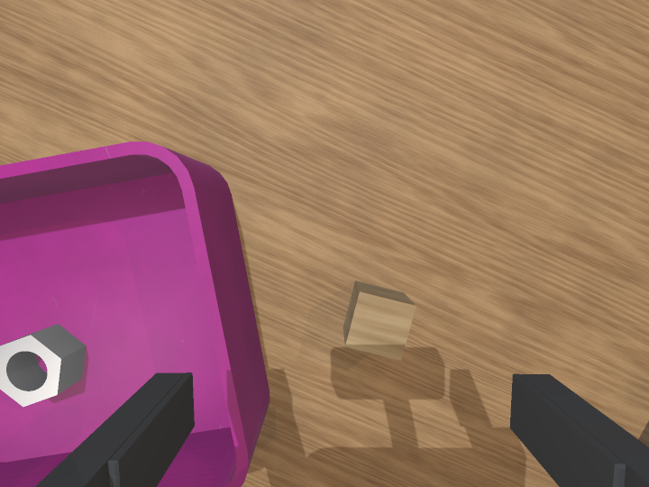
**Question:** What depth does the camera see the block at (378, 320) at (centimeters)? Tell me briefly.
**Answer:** Its depth is about 18.5 centimeters.

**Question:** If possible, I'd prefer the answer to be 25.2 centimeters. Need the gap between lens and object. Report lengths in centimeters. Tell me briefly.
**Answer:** About 18.5 centimeters from the camera.

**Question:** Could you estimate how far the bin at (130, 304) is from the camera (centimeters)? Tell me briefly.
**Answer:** Around 21.6 centimeters.

